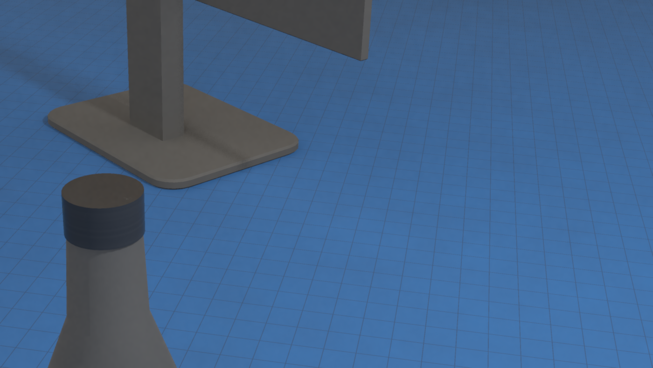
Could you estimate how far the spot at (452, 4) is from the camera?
1.53 m
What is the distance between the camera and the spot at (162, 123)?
0.98 m
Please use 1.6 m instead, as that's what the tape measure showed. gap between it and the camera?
1.6 m
